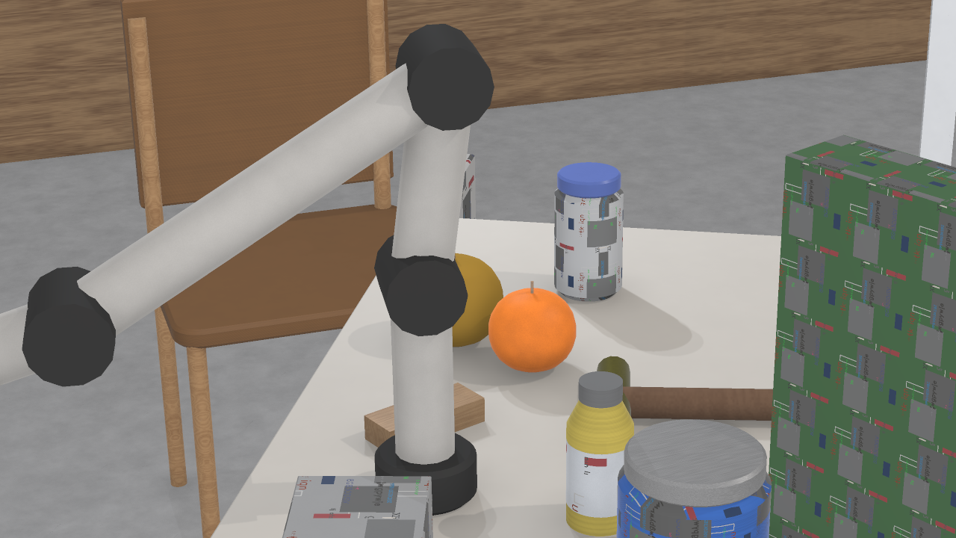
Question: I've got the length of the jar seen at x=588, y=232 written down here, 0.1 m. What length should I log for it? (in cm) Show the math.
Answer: True span = 10.0 cm (your figure)
Answer: 10.0 cm
